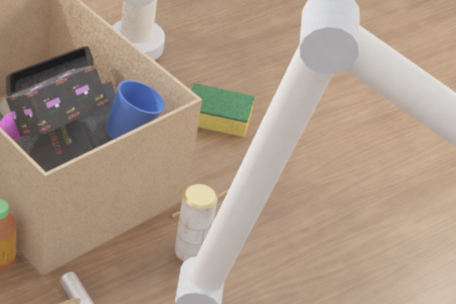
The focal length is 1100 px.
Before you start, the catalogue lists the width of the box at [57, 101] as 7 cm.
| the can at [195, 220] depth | 162 cm |
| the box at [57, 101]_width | 7 cm |
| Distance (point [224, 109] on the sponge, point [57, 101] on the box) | 40 cm |
